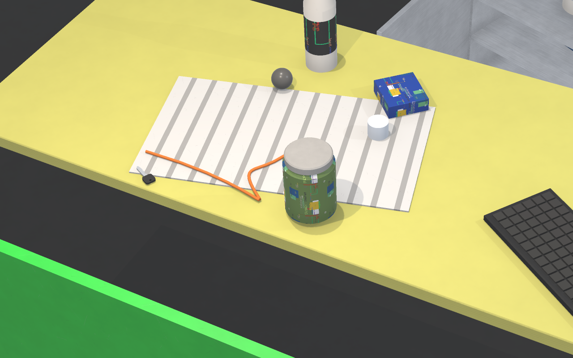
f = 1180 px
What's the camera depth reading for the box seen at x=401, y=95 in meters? Approx. 2.11 meters
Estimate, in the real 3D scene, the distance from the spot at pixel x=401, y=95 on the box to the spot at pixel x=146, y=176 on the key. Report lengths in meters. Approx. 0.48 meters
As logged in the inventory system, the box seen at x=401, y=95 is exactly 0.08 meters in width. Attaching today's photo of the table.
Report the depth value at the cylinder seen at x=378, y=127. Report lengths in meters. Approx. 2 meters
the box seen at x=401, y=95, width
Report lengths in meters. 0.08 meters
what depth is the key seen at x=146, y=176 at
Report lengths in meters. Approx. 1.98 meters
